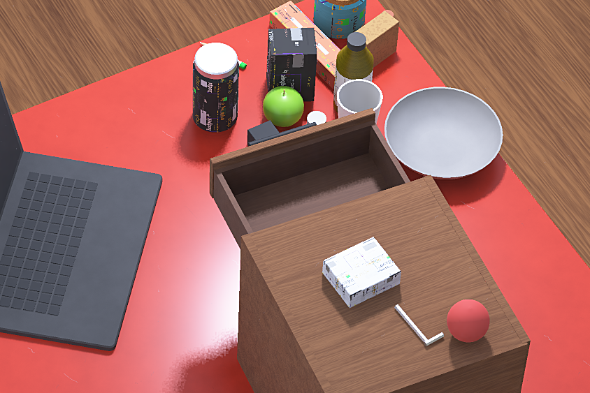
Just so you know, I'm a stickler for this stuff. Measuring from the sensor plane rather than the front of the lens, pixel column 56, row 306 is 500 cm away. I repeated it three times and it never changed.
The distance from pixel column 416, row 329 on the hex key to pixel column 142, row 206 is 86 cm.
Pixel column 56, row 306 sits 500 cm from the camera.
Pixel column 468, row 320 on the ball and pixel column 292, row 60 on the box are 101 cm apart.
